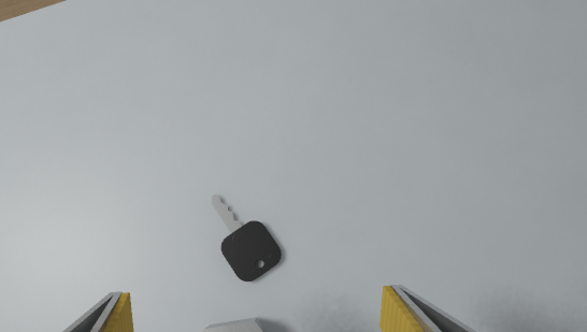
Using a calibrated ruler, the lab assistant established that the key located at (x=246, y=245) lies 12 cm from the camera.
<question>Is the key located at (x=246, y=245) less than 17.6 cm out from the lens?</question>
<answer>yes</answer>
